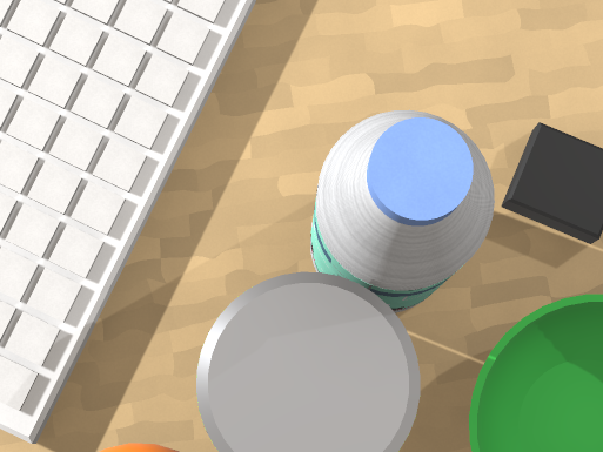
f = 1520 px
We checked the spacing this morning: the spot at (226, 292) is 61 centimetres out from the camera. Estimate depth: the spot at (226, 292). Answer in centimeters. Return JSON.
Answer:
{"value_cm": 61}
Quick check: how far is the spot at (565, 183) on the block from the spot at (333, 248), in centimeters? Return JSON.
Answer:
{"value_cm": 14.6}
